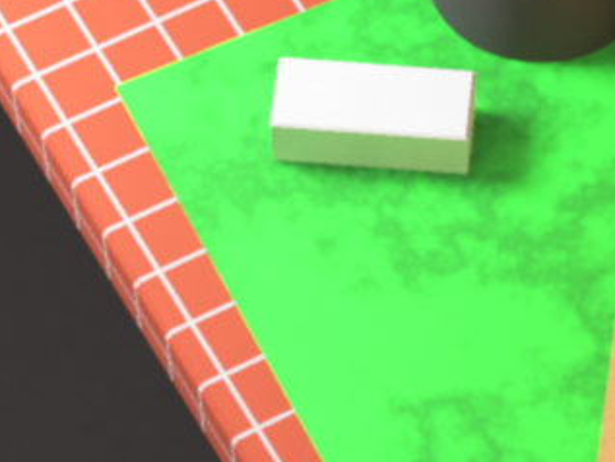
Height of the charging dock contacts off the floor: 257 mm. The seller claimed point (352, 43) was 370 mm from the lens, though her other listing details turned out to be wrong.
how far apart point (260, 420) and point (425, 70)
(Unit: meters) They're about 0.13m apart.
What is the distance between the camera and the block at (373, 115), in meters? I'd say 1.27m.
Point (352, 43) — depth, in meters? Roughly 1.31m.
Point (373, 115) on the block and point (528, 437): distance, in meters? Approximately 0.12m.
